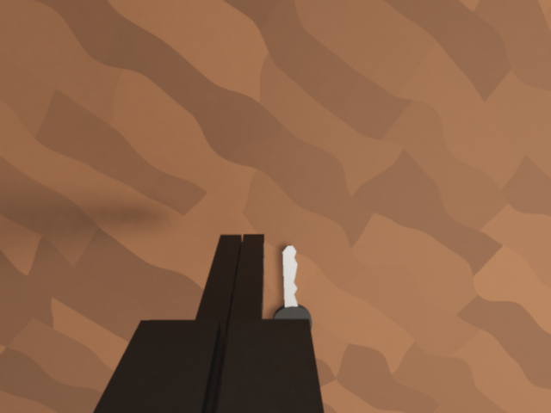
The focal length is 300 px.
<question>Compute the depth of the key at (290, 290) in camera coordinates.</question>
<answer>It's roughly 15.3 centimeters from the lens.</answer>
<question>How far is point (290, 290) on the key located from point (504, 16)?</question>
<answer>Roughly 15.5 centimeters.</answer>
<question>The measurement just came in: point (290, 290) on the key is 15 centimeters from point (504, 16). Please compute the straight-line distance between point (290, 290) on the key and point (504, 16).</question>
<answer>Straight line: 15 centimeters.</answer>
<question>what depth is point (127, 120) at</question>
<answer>13 centimeters.</answer>
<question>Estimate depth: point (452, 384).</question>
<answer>Depth: 16.7 centimeters.</answer>
